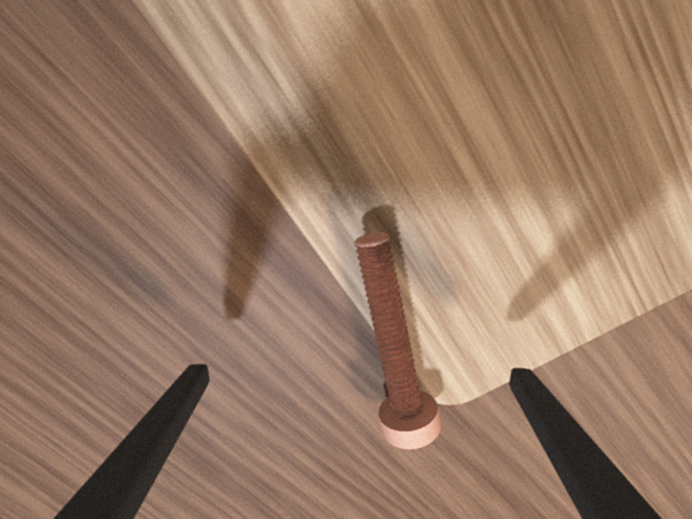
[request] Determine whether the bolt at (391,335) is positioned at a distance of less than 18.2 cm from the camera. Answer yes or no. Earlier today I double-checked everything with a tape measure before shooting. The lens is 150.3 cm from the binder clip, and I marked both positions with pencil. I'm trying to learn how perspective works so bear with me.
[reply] Yes
